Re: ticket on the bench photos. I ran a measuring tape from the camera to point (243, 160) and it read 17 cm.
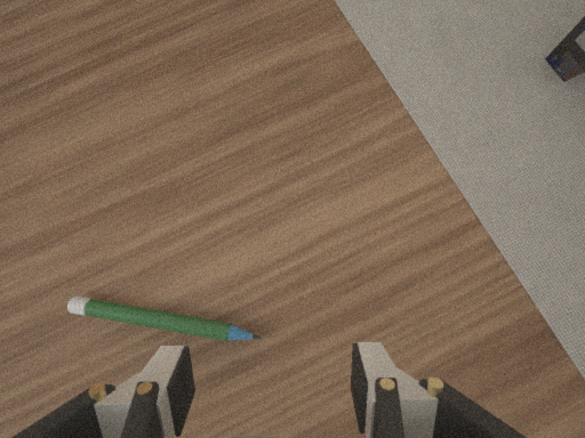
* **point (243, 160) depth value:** 17 cm.
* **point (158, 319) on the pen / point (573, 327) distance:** 89.5 cm.
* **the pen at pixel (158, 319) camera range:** 14.6 cm.
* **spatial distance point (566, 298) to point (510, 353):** 79.5 cm.
